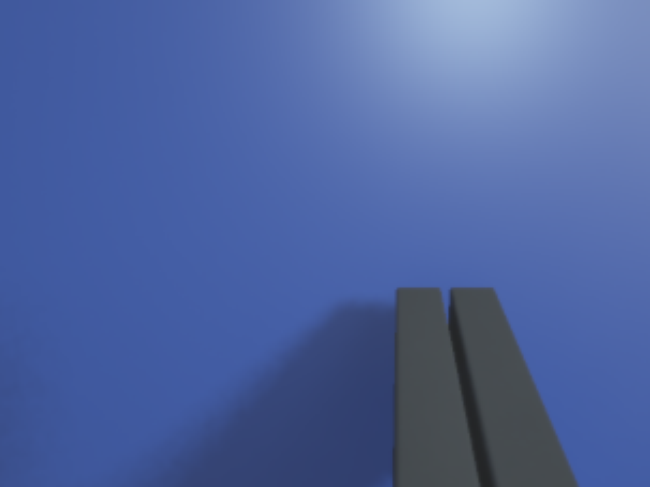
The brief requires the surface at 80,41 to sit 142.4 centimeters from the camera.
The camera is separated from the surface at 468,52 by 10.2 centimeters.
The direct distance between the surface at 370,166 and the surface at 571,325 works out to 3.4 centimeters.
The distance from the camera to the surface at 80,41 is 11 centimeters.
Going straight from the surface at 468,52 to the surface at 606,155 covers 2.2 centimeters.
